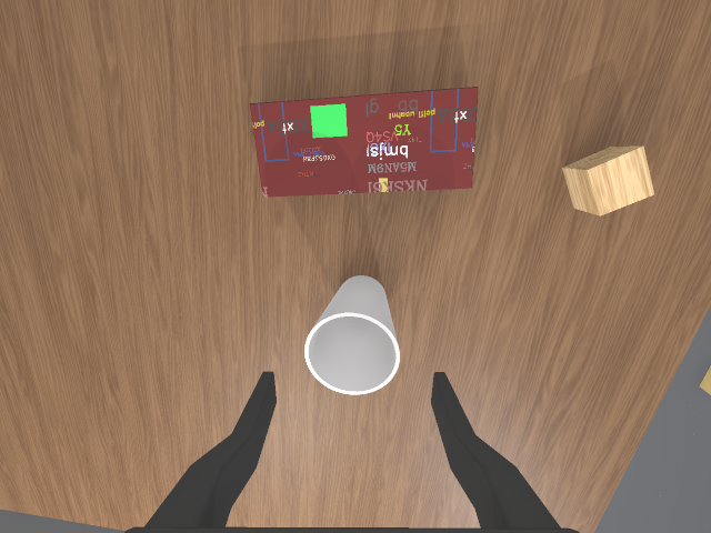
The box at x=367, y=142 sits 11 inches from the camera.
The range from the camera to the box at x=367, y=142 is 11 inches.
